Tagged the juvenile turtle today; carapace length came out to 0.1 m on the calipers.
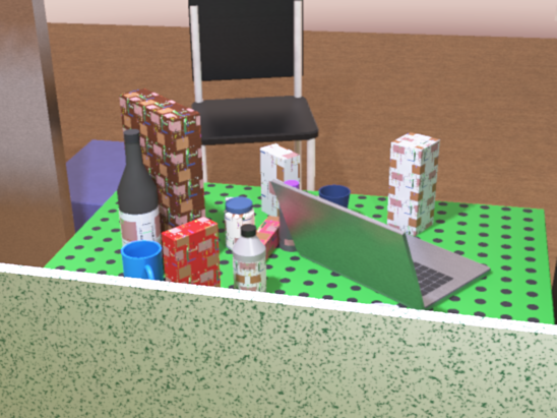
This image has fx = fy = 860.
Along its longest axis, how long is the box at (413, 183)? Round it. 0.2 m or so.
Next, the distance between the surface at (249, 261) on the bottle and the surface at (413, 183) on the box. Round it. Straight line: 0.4 m.
